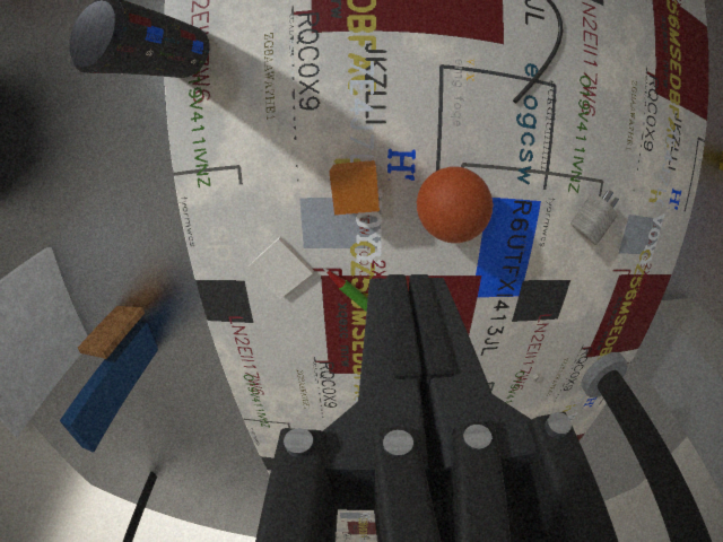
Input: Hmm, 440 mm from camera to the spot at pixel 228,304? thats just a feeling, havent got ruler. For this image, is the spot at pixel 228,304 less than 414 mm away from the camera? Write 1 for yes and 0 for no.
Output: 1
